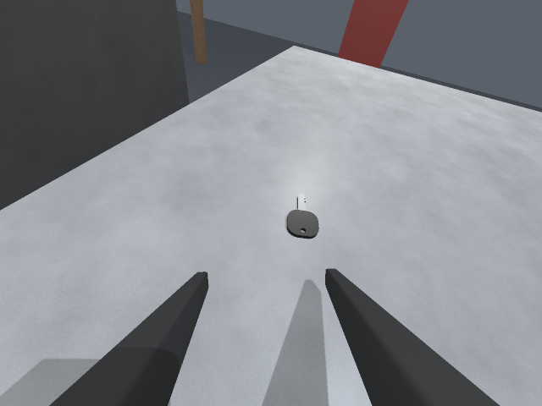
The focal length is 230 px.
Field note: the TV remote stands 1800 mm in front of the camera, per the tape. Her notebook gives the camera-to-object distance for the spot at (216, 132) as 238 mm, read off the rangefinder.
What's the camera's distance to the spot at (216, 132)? 238 mm
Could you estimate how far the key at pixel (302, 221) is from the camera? 168 mm
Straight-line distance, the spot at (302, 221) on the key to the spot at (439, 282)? 99 mm
